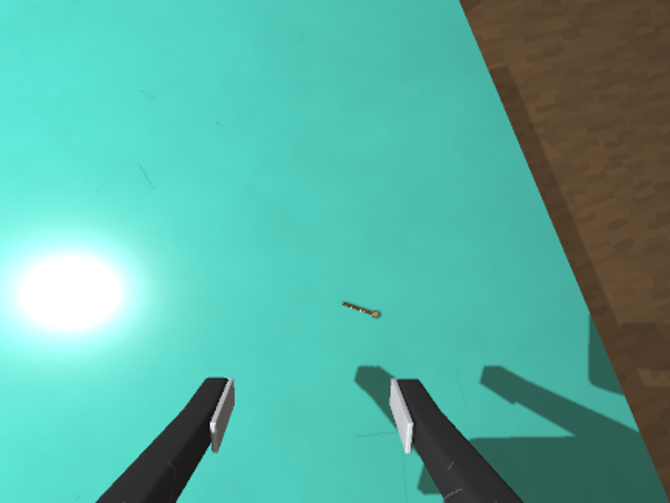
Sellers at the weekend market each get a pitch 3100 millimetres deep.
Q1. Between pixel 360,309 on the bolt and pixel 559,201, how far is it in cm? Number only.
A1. 123.3

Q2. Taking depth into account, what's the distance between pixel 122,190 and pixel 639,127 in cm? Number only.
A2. 167.6

